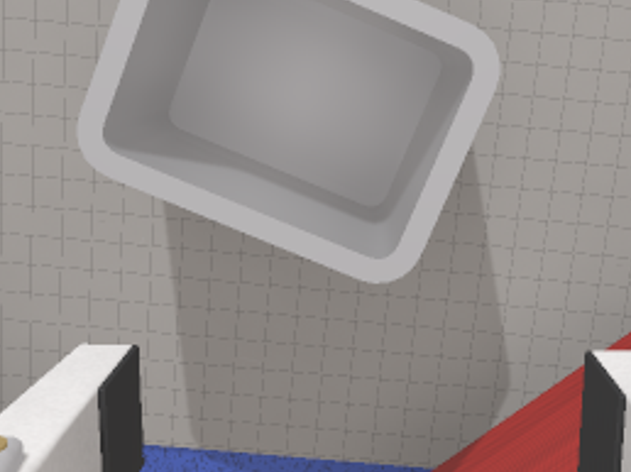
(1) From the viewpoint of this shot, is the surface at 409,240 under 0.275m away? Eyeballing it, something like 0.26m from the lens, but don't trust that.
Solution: Yes.
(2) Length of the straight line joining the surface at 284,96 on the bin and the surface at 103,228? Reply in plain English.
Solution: In the real scene, the surface at 284,96 on the bin and the surface at 103,228 are separated by 0.082m, point to point.
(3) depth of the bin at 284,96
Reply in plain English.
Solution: The range from the camera to the bin at 284,96 is 0.283m.
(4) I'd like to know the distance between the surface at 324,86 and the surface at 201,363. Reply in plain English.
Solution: The straight-line distance between the surface at 324,86 and the surface at 201,363 is 0.112m.
